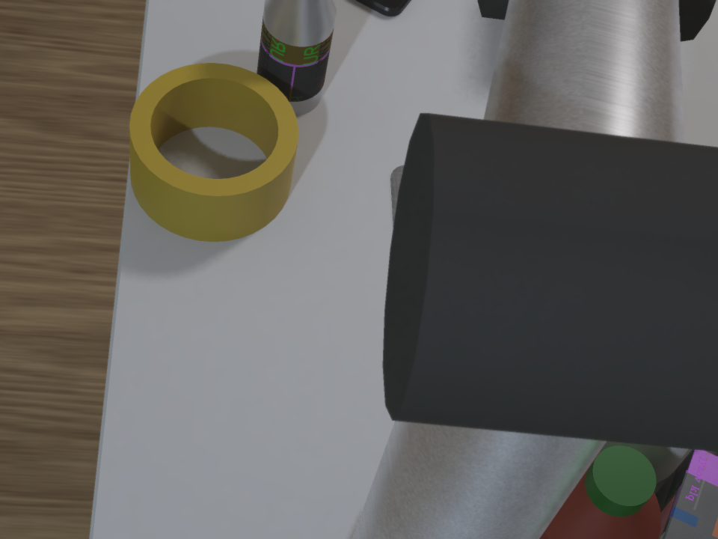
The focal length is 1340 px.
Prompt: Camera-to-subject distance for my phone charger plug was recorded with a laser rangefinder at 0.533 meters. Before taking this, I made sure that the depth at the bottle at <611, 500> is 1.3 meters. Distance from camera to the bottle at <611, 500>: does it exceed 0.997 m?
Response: Yep.

